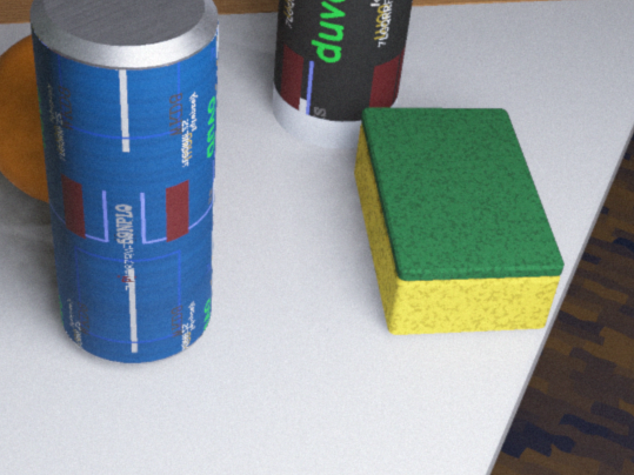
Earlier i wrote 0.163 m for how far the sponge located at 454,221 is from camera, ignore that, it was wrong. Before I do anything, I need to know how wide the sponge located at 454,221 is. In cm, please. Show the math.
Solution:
Distance: about 45.8 cm
Edges: (364, 222), (544, 214)
Size in the image = sqrt((544 - 364)^2 + (222 - 214)^2) = 180 px
Focal length: about 1170 px
Physical size = distance * size in the image / focal length = 45.8 * 180 / 1170 = 7.0 cm
